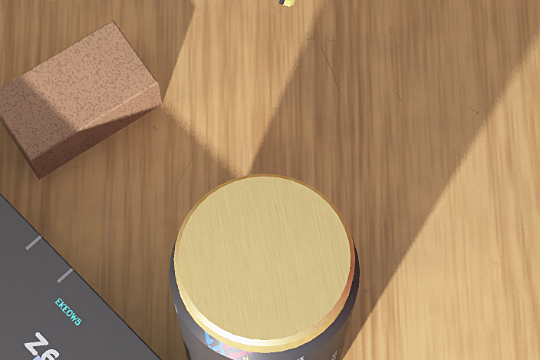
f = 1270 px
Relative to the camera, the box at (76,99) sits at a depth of 64 centimetres.
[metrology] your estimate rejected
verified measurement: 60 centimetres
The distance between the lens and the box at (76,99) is 60 centimetres.
